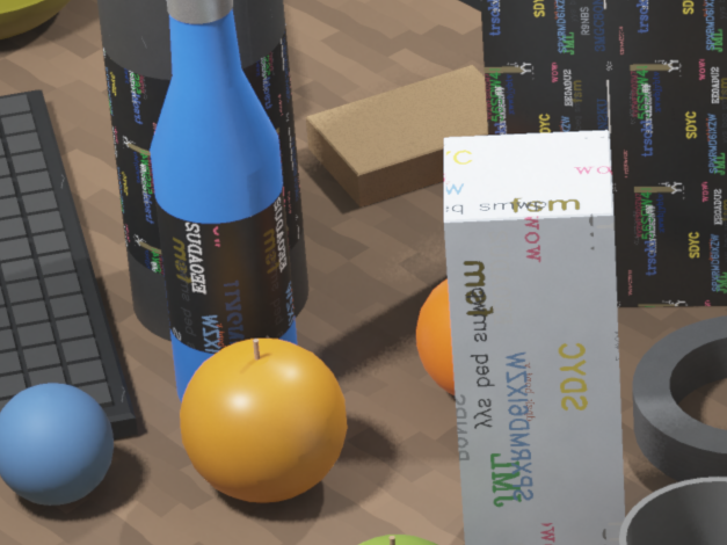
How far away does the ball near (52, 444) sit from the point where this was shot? About 1.97 meters.
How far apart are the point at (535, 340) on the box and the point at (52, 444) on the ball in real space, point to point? About 0.26 meters.
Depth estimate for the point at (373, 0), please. About 2.35 meters.
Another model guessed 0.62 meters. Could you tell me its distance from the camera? About 2.35 meters.
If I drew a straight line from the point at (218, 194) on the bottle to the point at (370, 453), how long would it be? About 0.15 meters.
